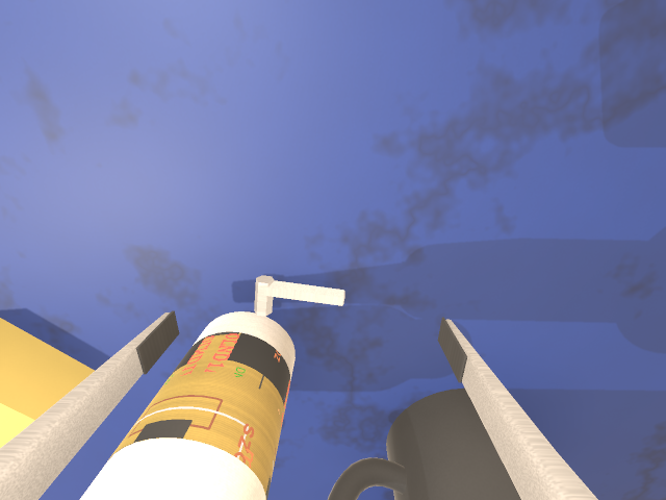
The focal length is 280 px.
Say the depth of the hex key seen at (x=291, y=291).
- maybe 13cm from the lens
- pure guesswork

Estimated at 11.5cm.

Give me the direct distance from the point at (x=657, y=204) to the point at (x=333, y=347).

Approximately 14.1cm.

